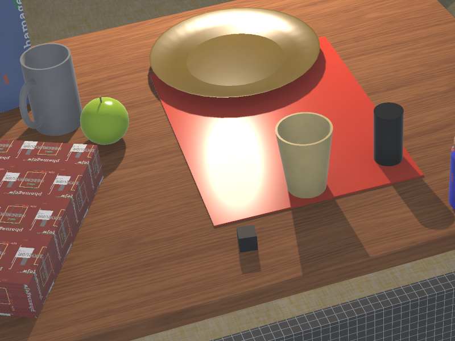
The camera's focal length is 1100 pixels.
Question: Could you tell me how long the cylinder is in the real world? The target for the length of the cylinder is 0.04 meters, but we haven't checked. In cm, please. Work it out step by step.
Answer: Distance from the camera: about 145.9 cm
Edges: (388, 102), (388, 166)
Size in the image = 166 - 102 = 64 px
Real size = distance from the camera * size in the image / focal length = 145.9 * 64 / 1100 = 8.5 cm
